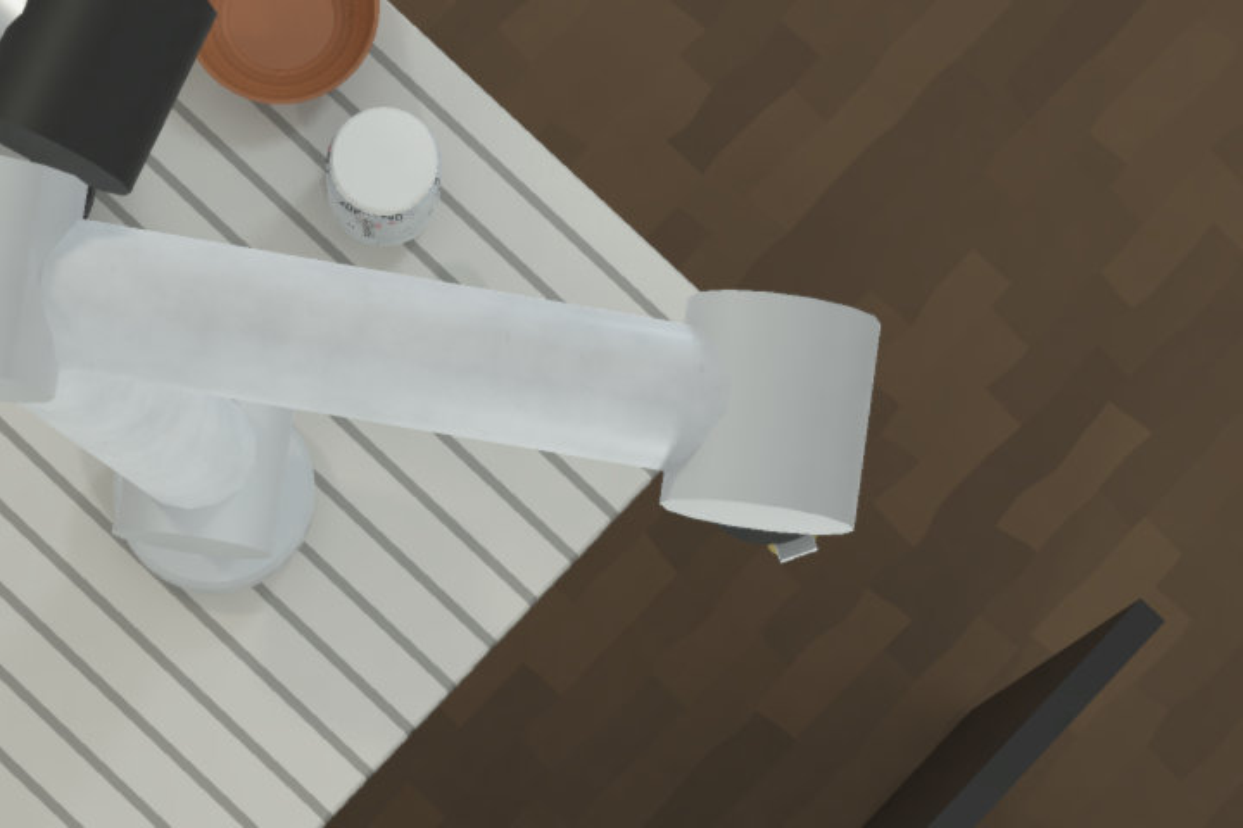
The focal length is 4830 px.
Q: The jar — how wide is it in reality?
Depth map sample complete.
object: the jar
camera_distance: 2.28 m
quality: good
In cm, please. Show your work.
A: Depth = 228.0 cm (your figure)
Endpoints: (327, 176), (441, 176)
Size in pixels = 441 − 327 = 114 px
Physical size = depth × size in pixels ÷ focal length = 228.0 × 114 ÷ 4830 = 5.4 cm
